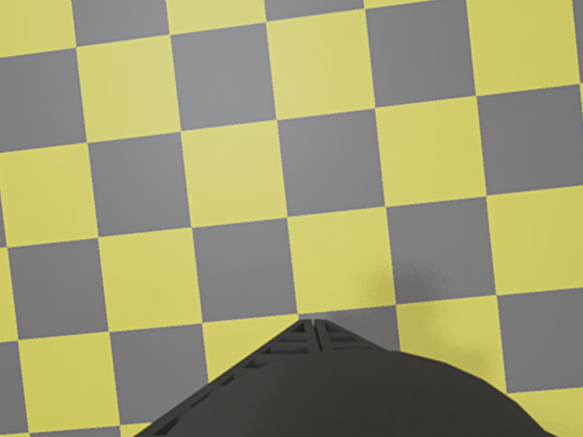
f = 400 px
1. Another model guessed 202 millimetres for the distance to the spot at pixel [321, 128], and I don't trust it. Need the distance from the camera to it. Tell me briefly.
The spot at pixel [321, 128] sits about 224 millimetres away.
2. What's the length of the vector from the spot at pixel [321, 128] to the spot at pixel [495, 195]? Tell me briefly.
I'd say 103 millimetres.
